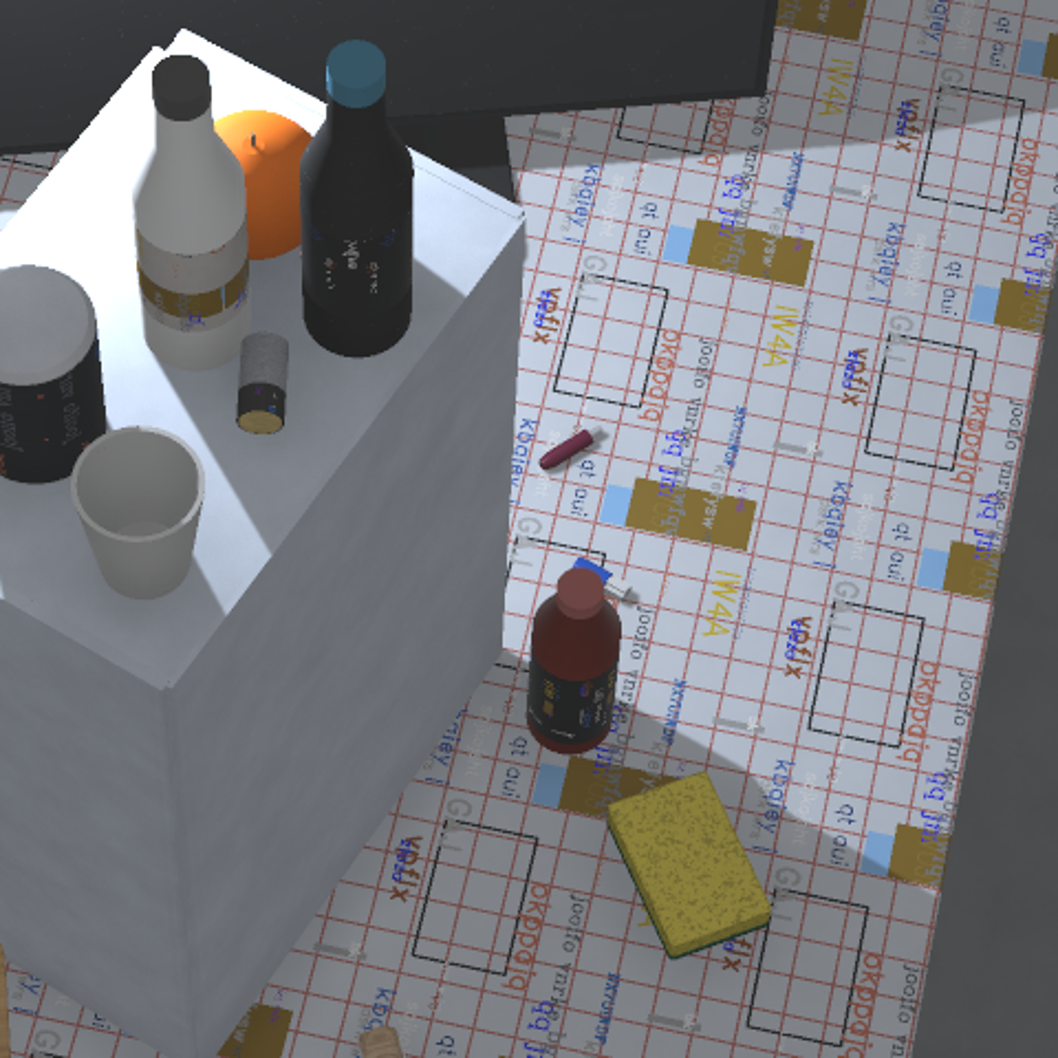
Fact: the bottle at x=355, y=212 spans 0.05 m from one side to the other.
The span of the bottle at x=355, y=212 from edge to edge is 0.05 m.
